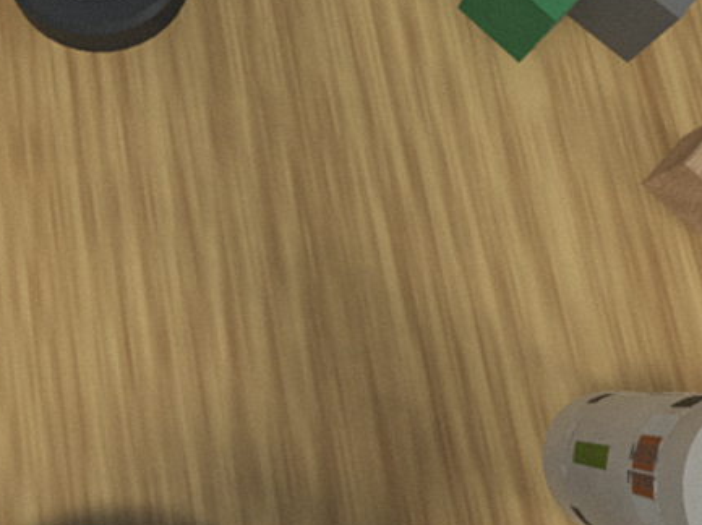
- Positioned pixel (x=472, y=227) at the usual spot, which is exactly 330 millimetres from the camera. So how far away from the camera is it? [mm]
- 330 millimetres
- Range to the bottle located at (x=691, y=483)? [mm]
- 218 millimetres
